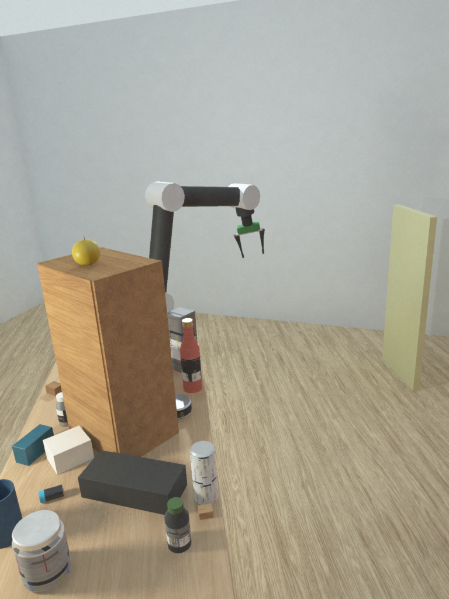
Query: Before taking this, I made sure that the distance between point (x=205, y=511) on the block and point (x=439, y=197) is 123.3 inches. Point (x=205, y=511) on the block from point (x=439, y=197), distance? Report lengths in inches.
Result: 123.3 inches
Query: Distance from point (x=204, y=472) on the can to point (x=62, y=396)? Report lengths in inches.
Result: roughly 20.6 inches
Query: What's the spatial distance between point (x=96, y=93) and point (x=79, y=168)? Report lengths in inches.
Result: roughly 27.2 inches
